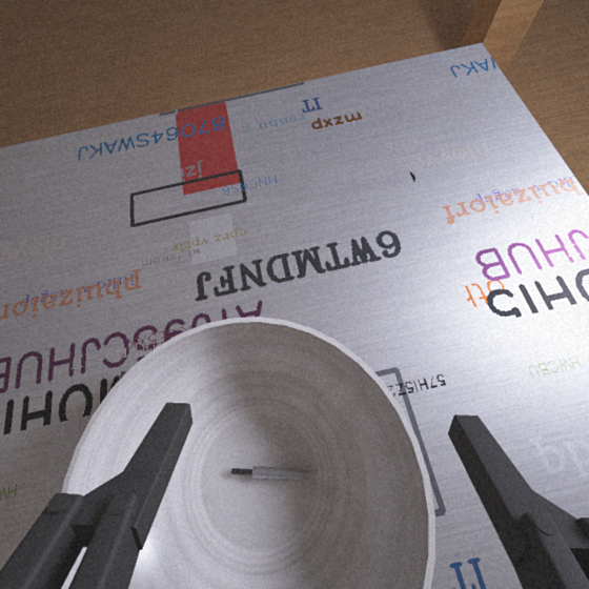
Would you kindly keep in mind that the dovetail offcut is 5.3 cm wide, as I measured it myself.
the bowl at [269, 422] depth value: 21.3 cm
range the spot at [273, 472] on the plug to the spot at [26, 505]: 16.8 cm
